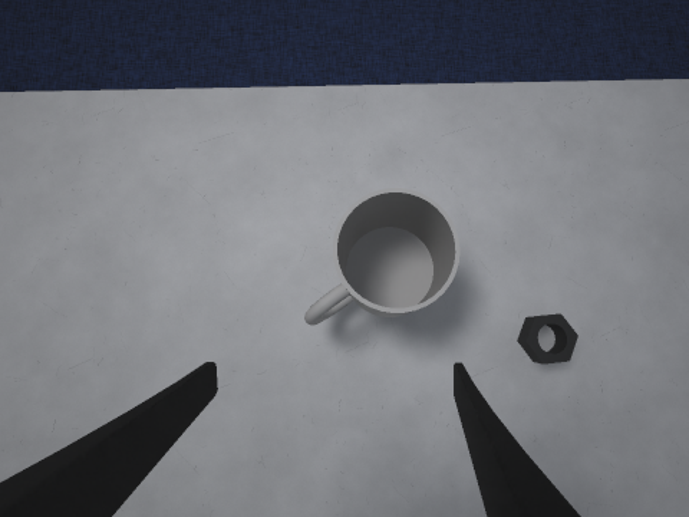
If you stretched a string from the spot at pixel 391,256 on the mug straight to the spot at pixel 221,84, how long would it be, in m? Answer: 1.35 metres
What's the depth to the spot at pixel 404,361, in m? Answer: 0.316 metres
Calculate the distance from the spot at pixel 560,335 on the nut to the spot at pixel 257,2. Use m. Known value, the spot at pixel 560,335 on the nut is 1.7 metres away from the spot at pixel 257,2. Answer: 1.7 metres
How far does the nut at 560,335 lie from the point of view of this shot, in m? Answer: 0.309 metres
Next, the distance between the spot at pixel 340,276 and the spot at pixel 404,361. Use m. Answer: 0.123 metres
